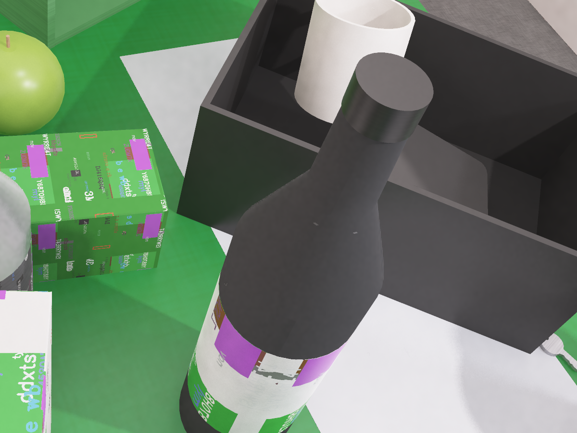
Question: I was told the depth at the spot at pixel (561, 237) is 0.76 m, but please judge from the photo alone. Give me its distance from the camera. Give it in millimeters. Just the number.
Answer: 607

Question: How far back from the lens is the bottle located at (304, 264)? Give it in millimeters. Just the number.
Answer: 323

